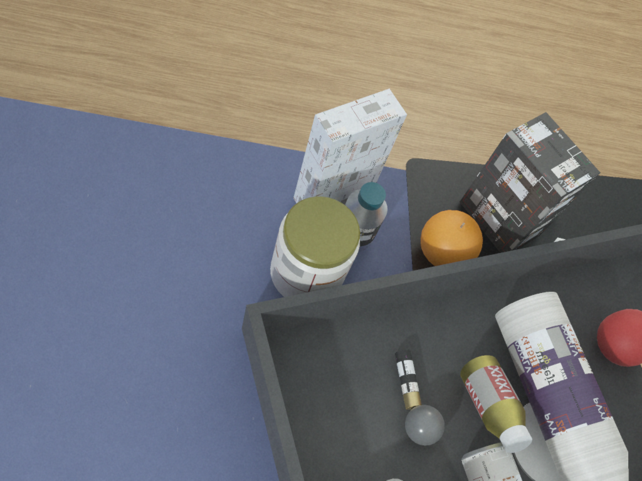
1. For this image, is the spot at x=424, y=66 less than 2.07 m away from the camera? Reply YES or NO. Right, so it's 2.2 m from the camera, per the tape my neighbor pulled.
NO
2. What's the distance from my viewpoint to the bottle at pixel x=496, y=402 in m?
0.87 m
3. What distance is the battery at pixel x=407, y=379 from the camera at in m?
0.92 m
